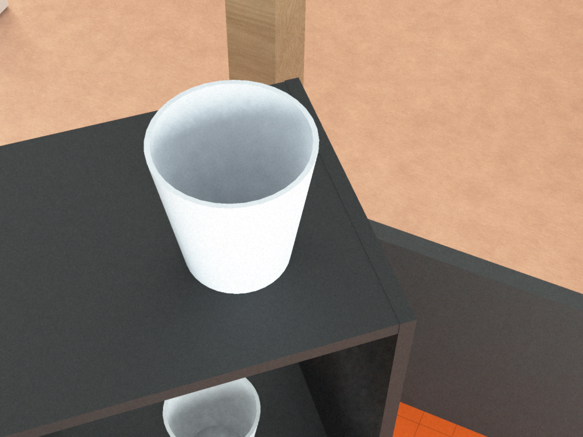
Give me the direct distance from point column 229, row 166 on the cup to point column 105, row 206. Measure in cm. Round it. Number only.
9
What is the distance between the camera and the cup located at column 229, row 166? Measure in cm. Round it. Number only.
57
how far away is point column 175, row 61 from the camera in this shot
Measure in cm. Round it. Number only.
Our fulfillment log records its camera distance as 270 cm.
270
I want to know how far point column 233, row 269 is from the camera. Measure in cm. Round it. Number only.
54
